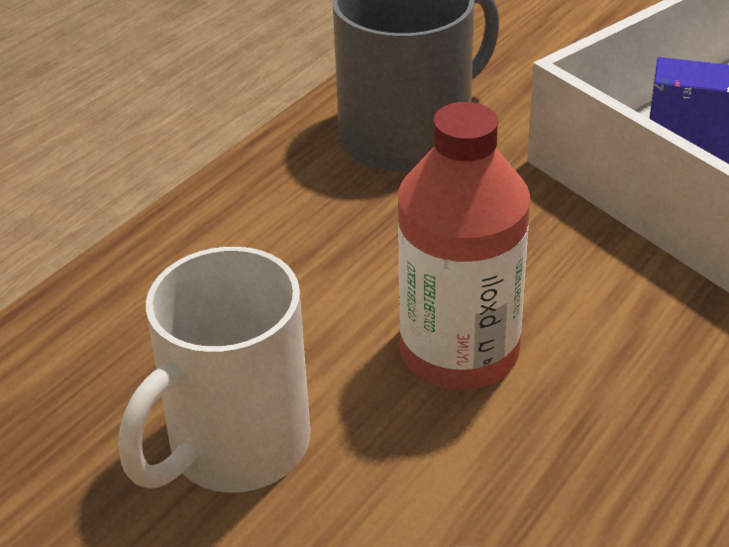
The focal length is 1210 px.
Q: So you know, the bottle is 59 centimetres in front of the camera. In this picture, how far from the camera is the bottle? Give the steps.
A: Depth = 59.0 cm (as stated)
Answer: 59.0 cm
